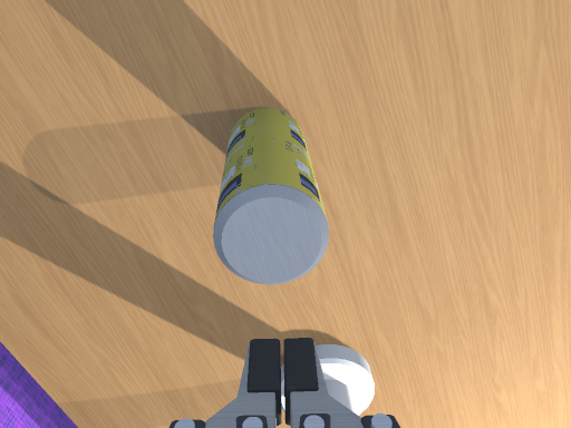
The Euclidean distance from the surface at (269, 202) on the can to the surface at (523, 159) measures 23.6 cm.
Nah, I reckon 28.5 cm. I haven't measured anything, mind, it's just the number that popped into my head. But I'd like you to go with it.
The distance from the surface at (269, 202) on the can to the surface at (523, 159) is 23.6 cm.
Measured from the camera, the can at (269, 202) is 19.6 cm away.
